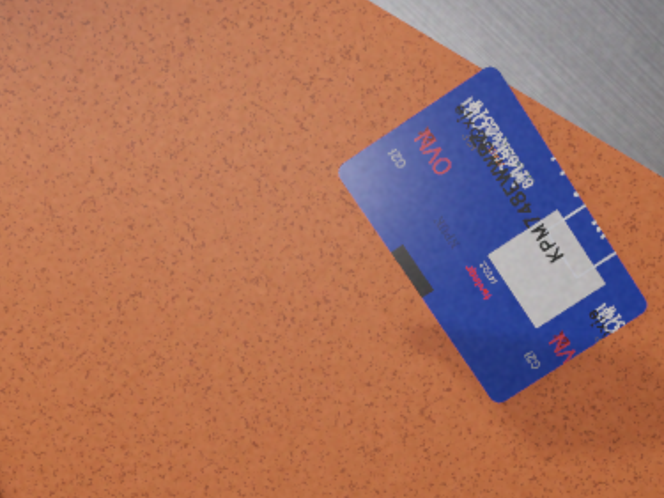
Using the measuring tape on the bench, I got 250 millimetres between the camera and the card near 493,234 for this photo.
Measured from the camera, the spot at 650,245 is 251 millimetres away.
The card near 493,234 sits 250 millimetres from the camera.
